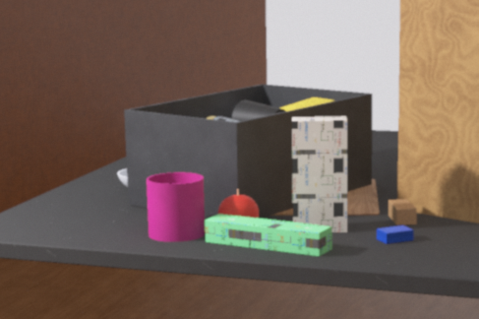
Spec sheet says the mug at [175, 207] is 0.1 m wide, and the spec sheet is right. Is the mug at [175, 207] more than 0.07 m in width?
yes
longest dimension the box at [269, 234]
0.23 m
